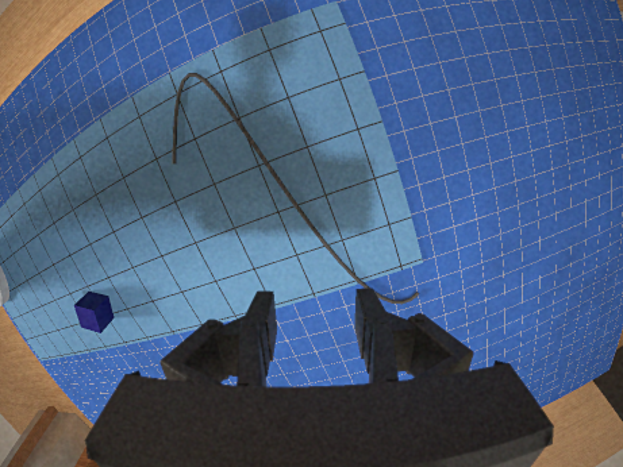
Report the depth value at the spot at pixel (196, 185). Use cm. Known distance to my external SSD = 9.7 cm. About 23.9 cm
